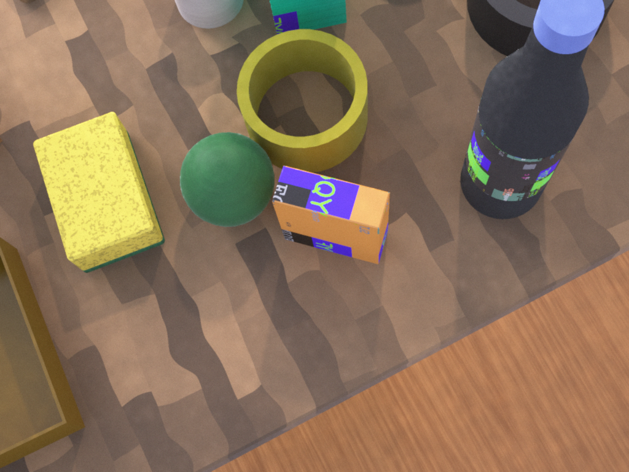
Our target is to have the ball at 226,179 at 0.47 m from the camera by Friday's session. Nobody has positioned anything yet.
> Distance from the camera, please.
0.57 m
